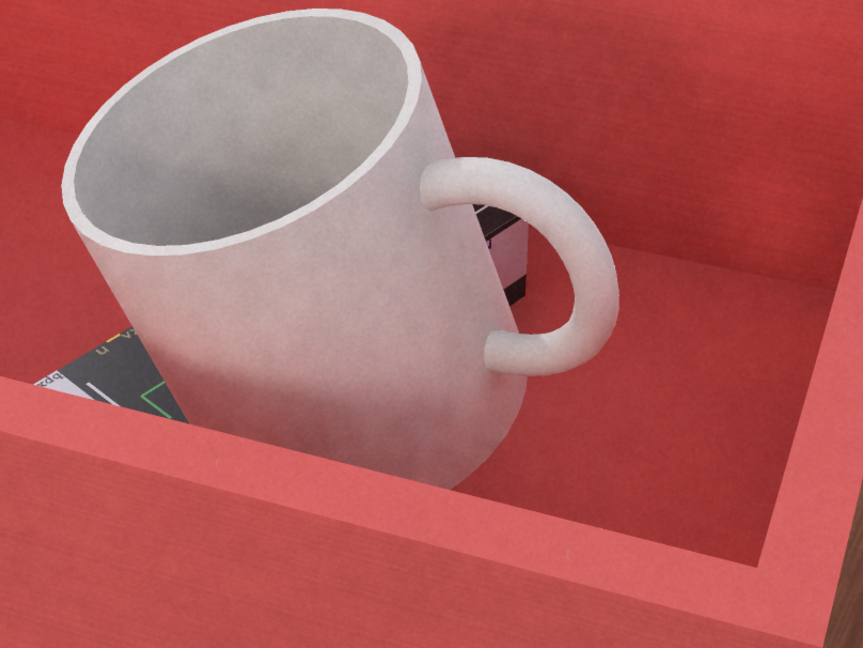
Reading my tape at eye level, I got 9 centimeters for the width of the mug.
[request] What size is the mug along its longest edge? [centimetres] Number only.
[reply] 12.7
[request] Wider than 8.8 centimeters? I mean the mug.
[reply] yes
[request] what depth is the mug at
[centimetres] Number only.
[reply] 36.4
